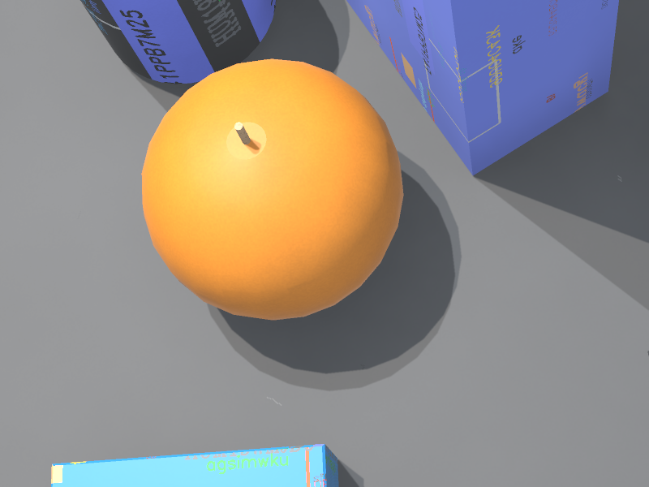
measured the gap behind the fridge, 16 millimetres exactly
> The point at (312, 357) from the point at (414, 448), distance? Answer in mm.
47 millimetres
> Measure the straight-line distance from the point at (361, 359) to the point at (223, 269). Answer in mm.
71 millimetres
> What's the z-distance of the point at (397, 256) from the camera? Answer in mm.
425 millimetres
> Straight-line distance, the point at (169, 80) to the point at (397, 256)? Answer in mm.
109 millimetres
